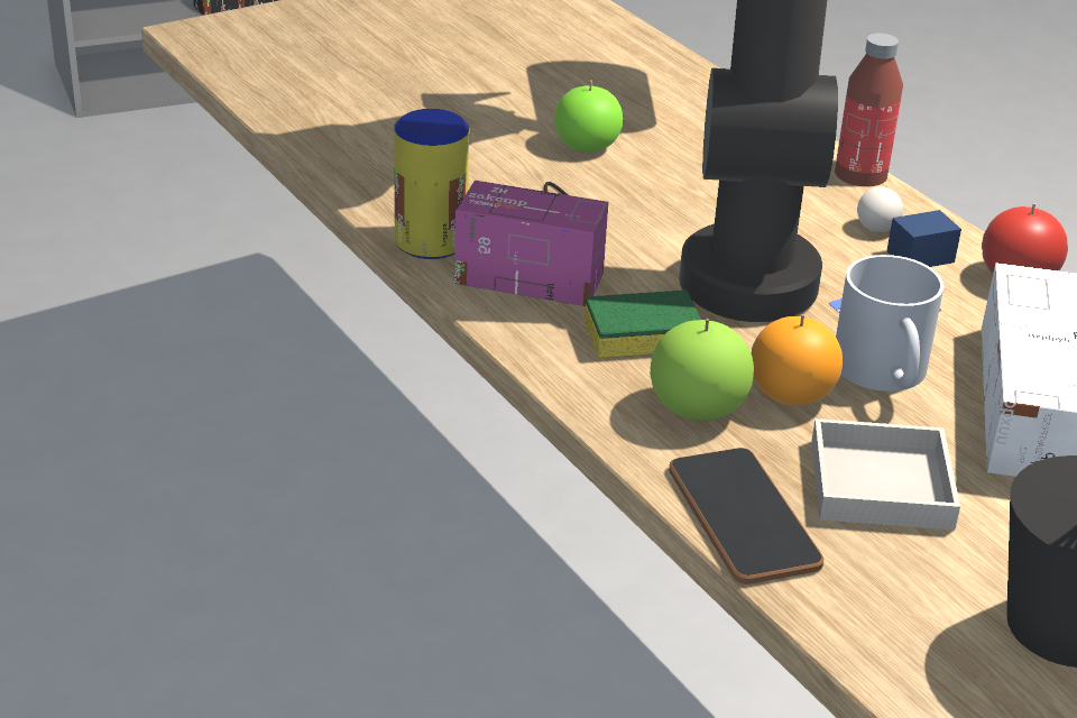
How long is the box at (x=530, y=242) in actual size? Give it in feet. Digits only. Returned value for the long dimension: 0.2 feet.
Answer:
0.2
